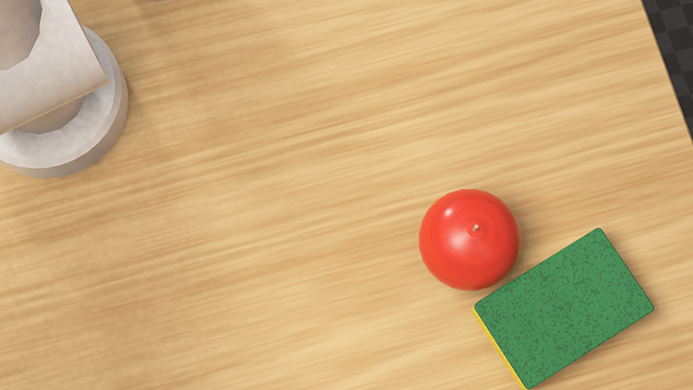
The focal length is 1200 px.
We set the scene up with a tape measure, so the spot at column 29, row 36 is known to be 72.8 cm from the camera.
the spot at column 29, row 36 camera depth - 72.8 cm
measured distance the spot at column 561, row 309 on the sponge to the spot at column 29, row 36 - 39.1 cm
